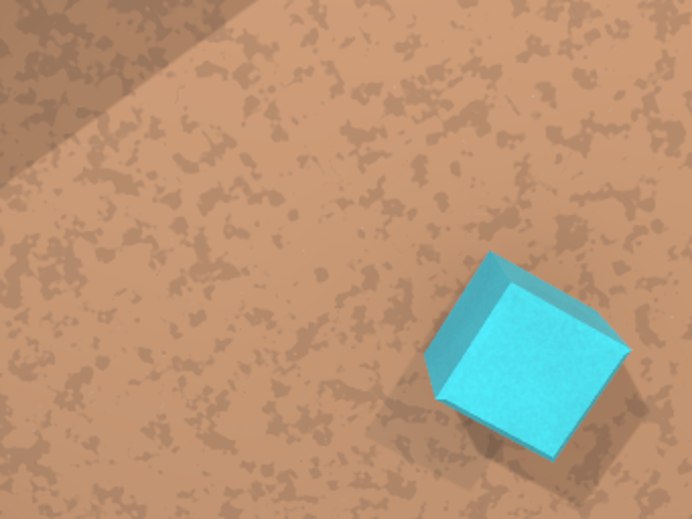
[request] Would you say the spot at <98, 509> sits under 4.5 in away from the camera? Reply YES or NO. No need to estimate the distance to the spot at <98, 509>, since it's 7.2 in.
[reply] NO
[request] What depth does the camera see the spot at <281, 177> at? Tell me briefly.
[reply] 6.5 in.
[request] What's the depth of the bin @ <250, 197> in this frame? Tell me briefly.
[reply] Depth: 6.6 in.
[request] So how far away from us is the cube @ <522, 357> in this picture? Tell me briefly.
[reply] 5.9 in.
